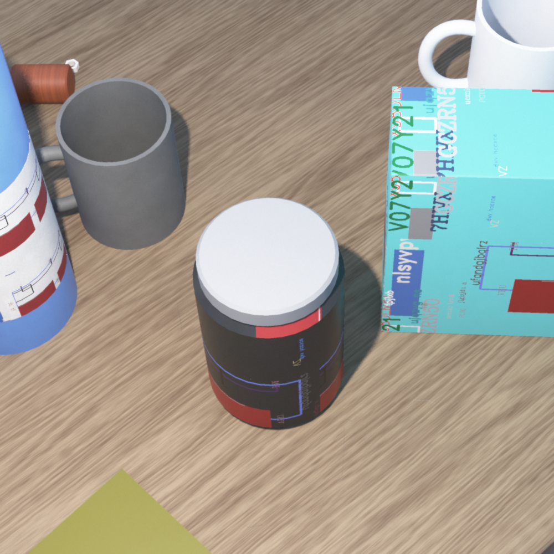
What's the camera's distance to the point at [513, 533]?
71.5 centimetres
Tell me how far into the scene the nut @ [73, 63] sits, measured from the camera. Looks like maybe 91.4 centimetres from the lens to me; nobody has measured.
93.5 centimetres
